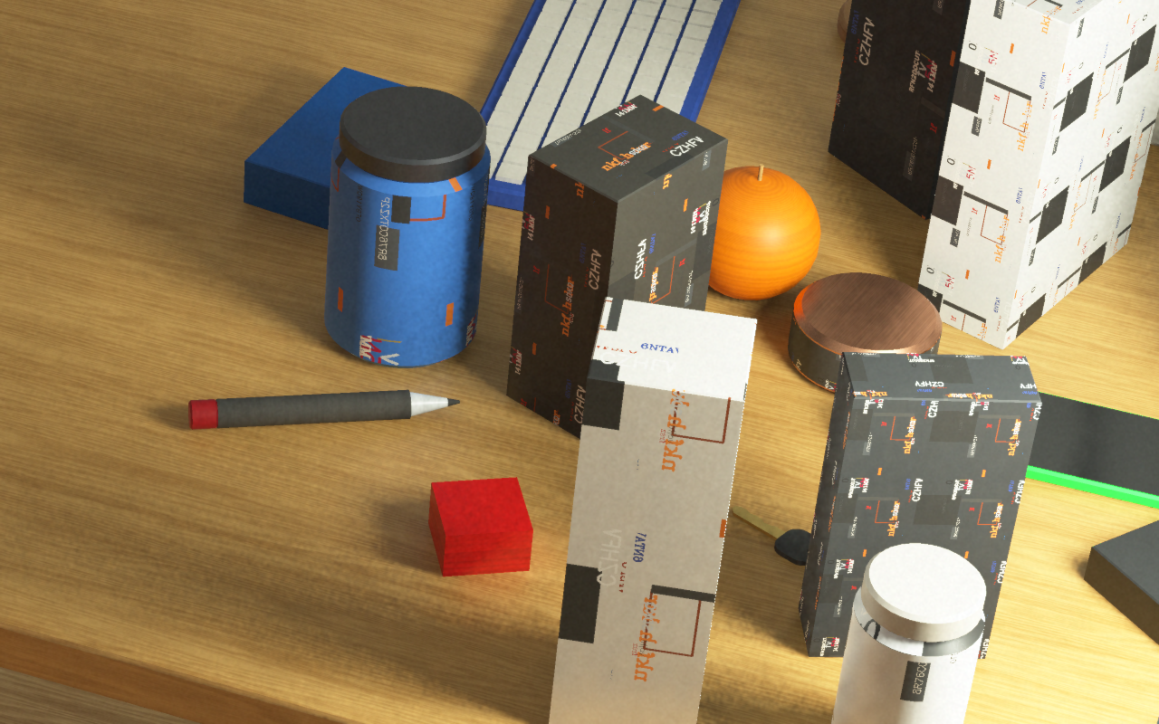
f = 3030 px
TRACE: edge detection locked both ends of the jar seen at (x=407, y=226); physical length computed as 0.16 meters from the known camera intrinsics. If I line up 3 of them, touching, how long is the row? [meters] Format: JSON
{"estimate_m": 0.48}

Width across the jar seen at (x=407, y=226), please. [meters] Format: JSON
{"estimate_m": 0.09}

